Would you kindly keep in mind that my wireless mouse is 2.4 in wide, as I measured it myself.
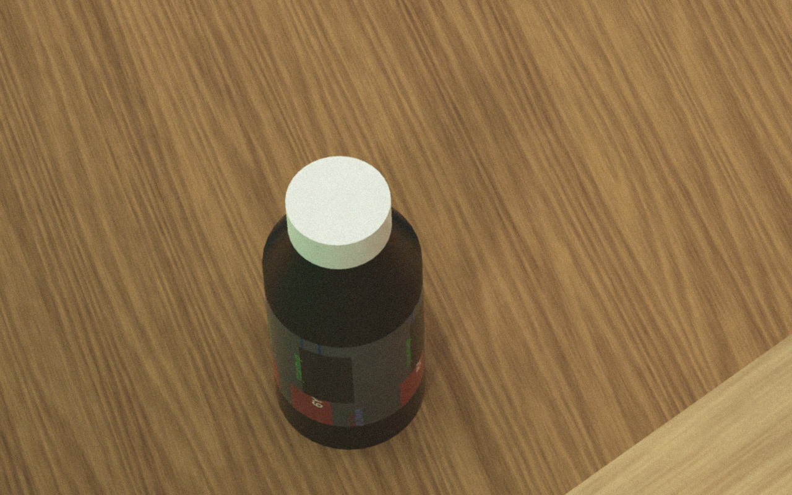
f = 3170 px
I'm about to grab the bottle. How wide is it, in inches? approx. 1.8 in
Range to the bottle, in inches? approx. 35.8 in
